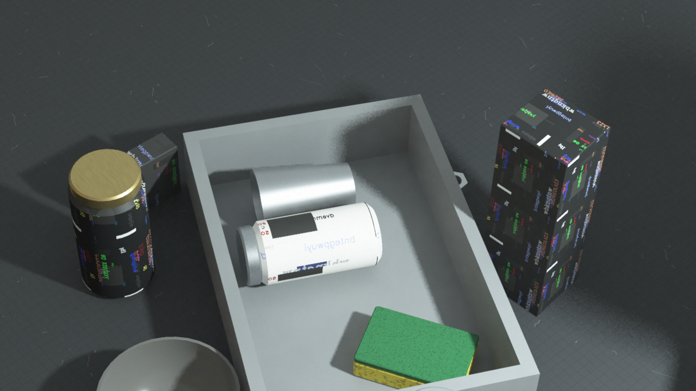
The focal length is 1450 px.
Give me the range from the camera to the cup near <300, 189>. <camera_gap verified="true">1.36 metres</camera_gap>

1.36 metres, going by the figure you gave.

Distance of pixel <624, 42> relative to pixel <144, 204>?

Straight line: 0.61 metres.

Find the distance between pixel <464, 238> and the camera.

Depth: 1.32 metres.

